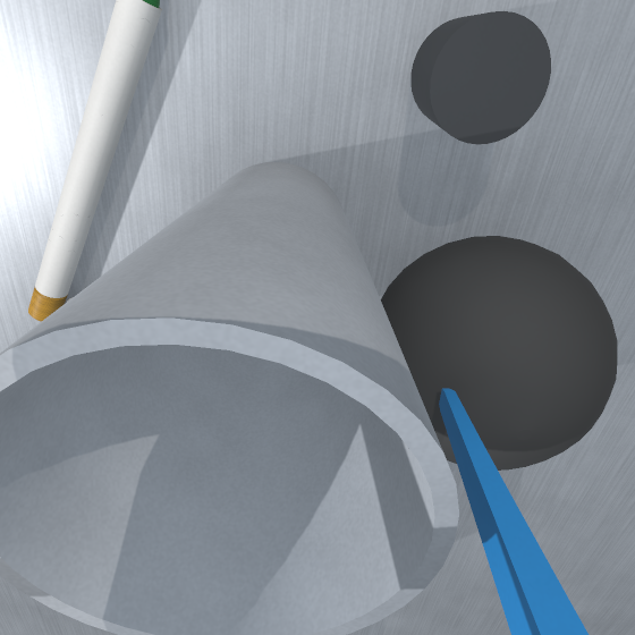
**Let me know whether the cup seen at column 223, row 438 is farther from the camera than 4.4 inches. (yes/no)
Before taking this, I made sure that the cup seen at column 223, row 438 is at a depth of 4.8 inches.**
Yes

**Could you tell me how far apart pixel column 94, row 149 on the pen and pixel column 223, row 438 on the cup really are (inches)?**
4 inches

